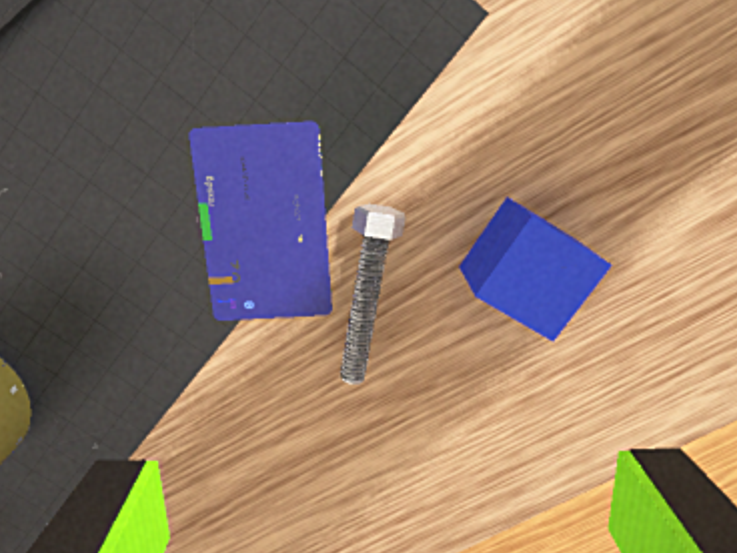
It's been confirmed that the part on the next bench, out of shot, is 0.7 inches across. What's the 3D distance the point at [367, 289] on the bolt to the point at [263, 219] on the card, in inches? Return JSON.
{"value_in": 2.1}

